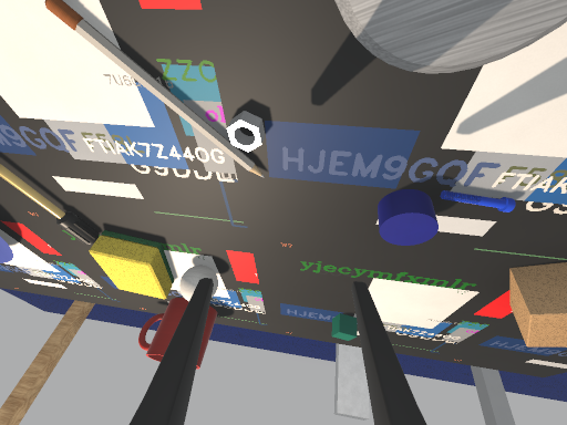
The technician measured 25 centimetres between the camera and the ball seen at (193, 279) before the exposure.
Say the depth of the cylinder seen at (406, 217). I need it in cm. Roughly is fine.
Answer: 15 centimetres.
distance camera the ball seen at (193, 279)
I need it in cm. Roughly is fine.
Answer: Depth: 25 centimetres.
